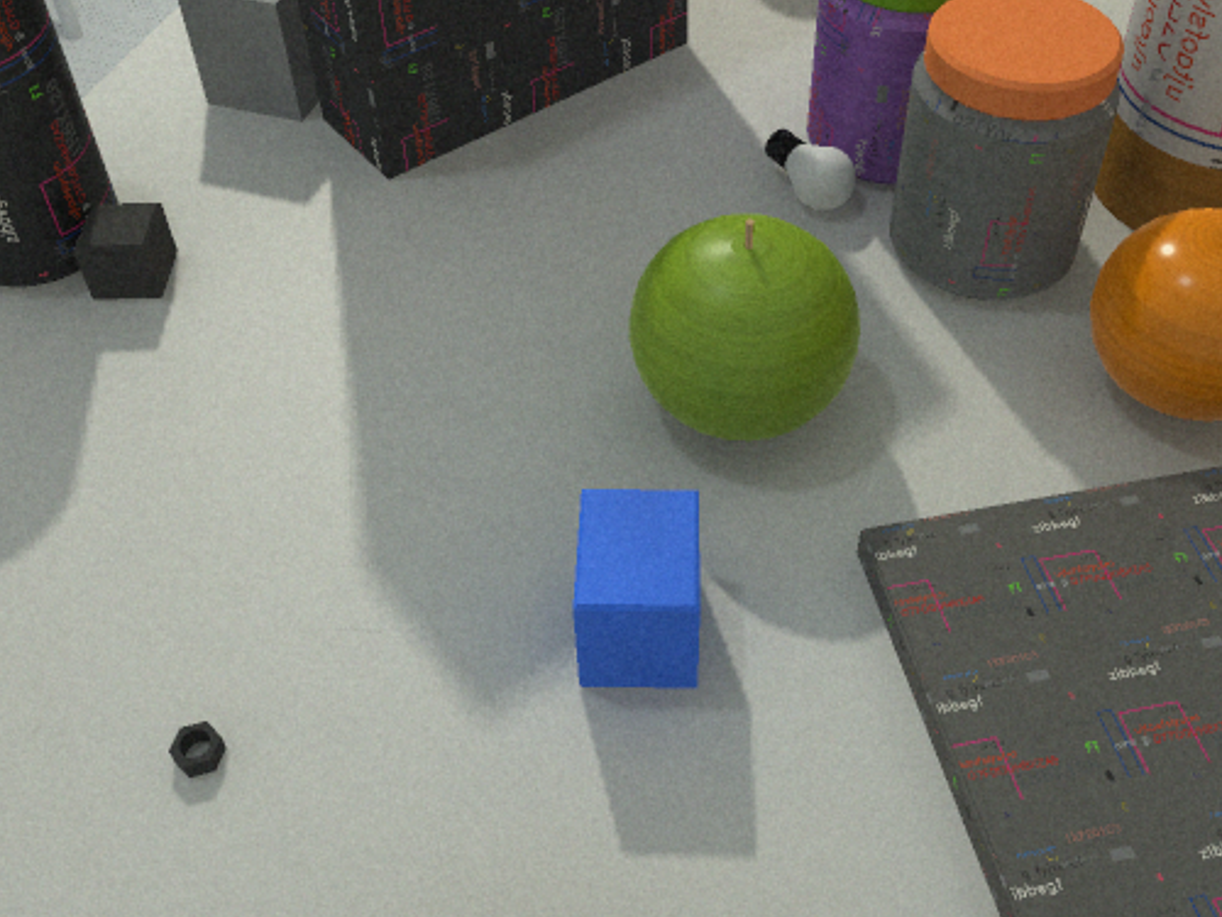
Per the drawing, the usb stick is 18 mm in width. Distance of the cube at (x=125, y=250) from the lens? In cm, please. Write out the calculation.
Physical span ≈ 3.9 cm
Endpoints: (74, 250), (177, 250)
Span in the image = 177 − 74 = 103 px
Focal length ≈ 1360 px
Depth = focal length × physical span / span in the image = 1360 × 3.9 / 103 = 51.5 cm
